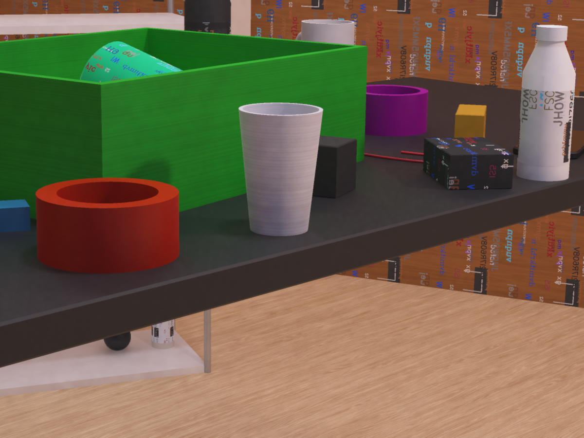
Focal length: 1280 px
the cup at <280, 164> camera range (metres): 1.011
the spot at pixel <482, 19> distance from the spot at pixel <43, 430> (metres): 1.664
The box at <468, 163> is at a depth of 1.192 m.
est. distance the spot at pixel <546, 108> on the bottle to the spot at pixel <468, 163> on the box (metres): 0.103
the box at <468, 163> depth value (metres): 1.192
